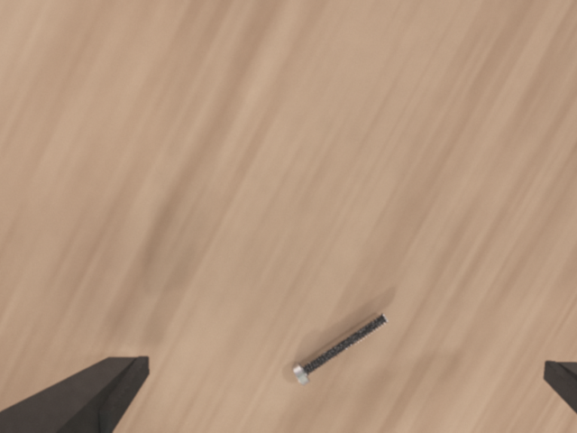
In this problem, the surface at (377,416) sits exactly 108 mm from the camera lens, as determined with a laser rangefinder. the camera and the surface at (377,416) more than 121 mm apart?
No

